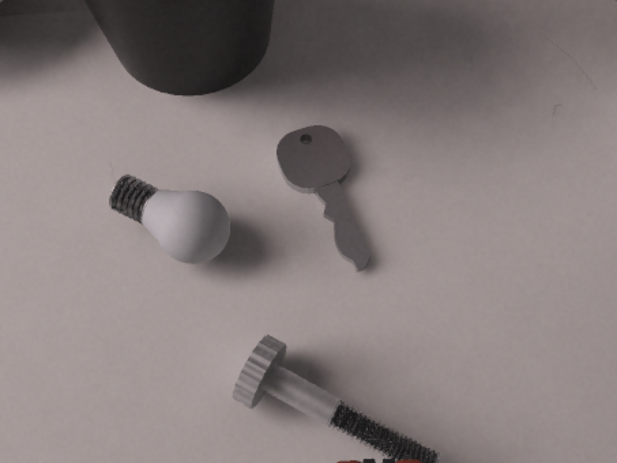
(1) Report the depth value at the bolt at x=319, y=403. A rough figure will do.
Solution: Approx. 17cm.
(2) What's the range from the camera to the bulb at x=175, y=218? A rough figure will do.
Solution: Approx. 19cm.
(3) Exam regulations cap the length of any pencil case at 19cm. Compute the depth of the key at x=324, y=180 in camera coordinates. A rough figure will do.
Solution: Approx. 21cm.
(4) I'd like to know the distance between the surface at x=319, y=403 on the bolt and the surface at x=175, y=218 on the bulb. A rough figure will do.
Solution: Approx. 6cm.
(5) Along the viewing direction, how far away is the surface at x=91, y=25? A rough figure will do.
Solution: Approx. 24cm.
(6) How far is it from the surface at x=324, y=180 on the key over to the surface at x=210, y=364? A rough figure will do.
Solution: Approx. 7cm.
